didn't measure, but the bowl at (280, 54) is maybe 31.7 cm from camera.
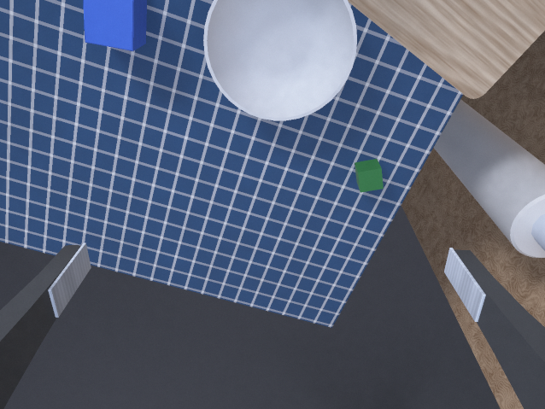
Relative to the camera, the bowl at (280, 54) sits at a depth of 40.5 cm.
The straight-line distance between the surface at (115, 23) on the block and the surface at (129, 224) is 23.6 cm.
